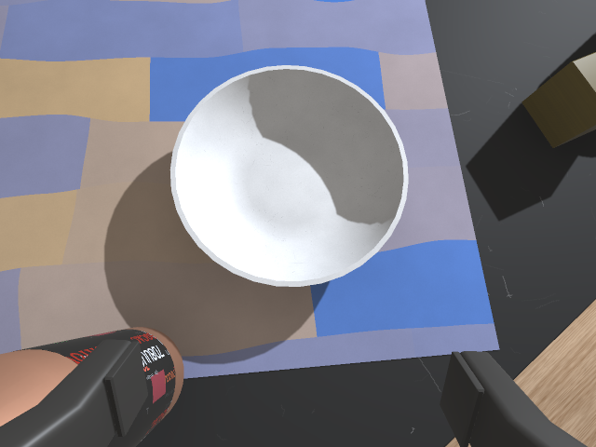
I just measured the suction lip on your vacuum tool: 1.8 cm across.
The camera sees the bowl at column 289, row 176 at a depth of 21.2 cm.
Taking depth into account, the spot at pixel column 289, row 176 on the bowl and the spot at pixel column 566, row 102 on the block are 20.1 cm apart.
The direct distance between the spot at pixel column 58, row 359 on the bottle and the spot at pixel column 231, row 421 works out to 11.2 cm.
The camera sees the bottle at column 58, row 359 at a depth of 10.2 cm.
